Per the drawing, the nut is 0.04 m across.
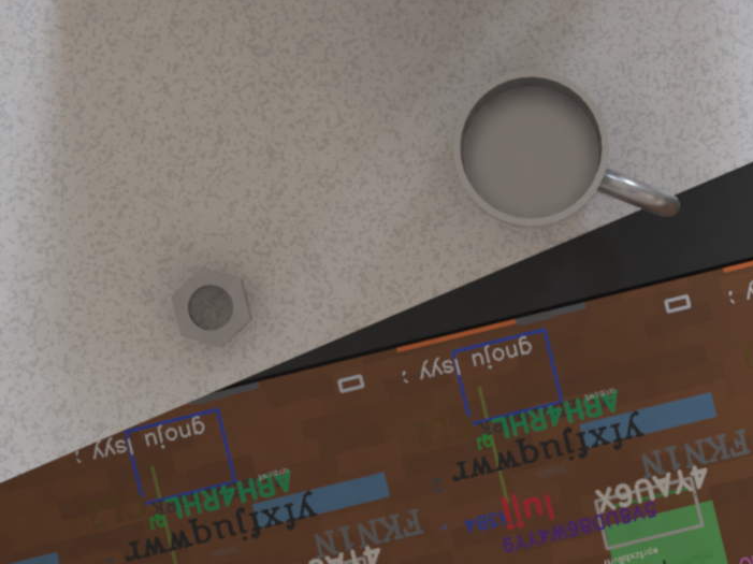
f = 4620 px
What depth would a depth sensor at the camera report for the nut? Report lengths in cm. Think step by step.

Physical span ≈ 4.0 cm (your figure)
Edge pixels: (182, 335), (240, 279)
Span in pixels = sqrt((240 - 182)^2 + (335 - 279)^2) = 81 px
Distance = focal length * physical span / span in pixels = 4620 * 4.0 / 81 = 228.1 cm
